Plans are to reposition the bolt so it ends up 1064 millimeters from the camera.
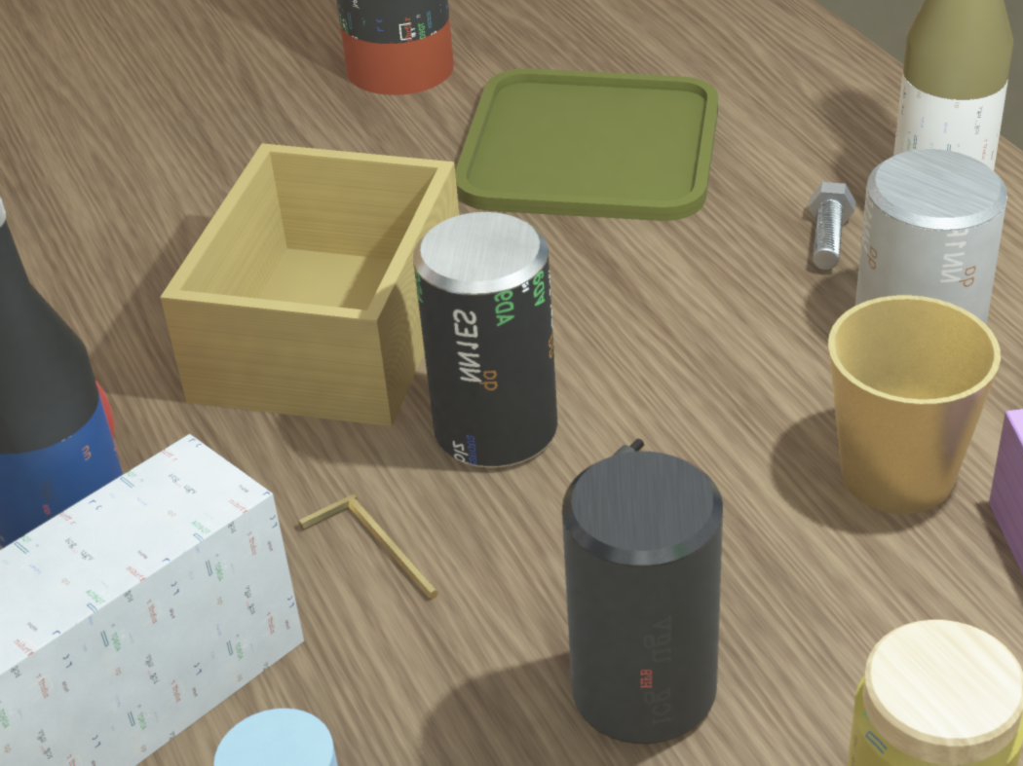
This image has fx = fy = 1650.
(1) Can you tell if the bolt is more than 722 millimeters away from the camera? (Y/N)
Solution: Y
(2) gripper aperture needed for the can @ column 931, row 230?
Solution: Just about 72 millimeters.
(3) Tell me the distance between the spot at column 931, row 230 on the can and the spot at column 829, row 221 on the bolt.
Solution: Looks like 158 millimeters.
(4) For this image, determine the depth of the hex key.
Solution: It's roughly 820 millimeters from the lens.
